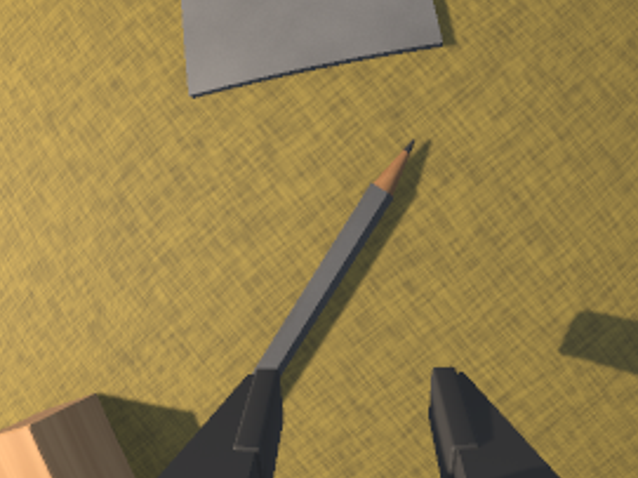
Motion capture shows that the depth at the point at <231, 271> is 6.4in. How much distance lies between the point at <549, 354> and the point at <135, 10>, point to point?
roughly 7.4in

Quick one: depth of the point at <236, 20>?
roughly 6.2in

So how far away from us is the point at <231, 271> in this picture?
6.4in

